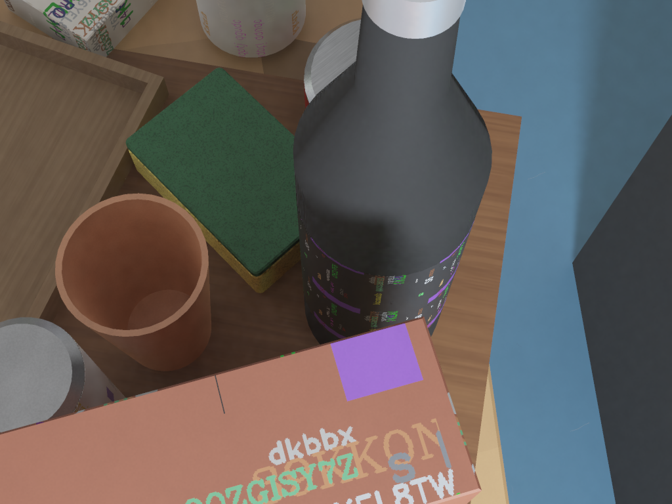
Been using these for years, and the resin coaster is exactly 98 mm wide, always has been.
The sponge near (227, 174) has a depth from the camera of 532 mm.
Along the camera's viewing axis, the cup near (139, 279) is 519 mm out.
